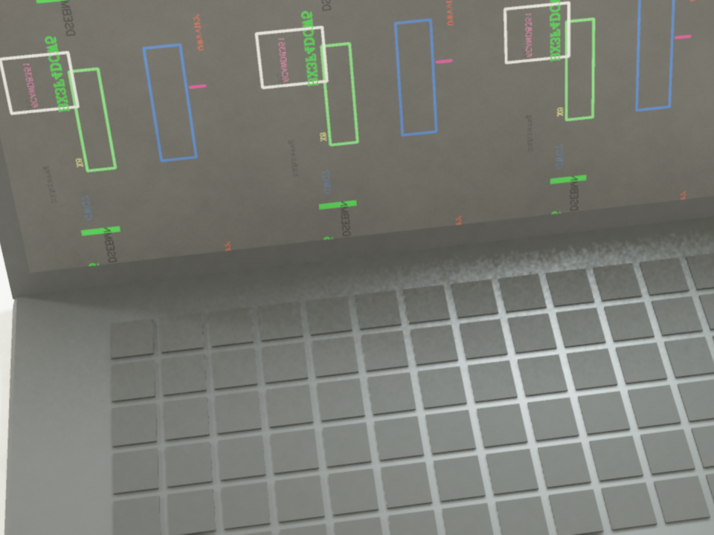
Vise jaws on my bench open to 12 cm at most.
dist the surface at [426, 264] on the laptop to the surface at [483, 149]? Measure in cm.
approx. 5.1 centimetres
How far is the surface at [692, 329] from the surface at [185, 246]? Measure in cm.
approx. 19.9 centimetres
